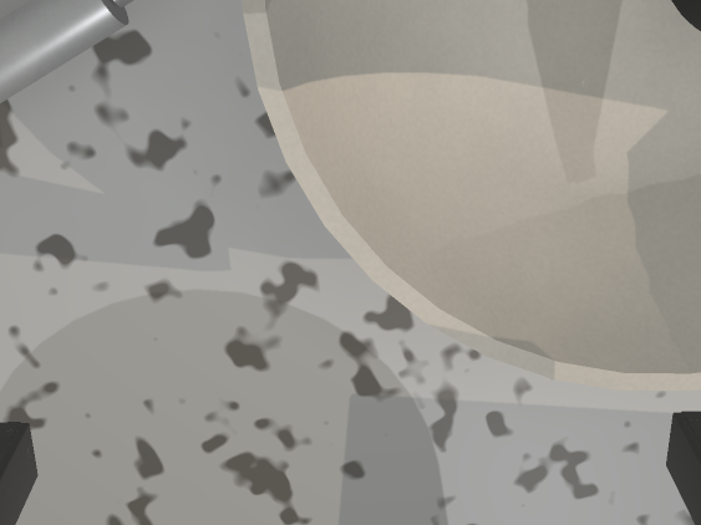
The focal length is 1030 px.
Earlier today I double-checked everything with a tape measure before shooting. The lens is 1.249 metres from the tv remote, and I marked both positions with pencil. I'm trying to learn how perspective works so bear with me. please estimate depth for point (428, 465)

0.201 metres

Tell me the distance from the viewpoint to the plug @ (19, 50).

0.158 metres

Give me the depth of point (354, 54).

0.153 metres

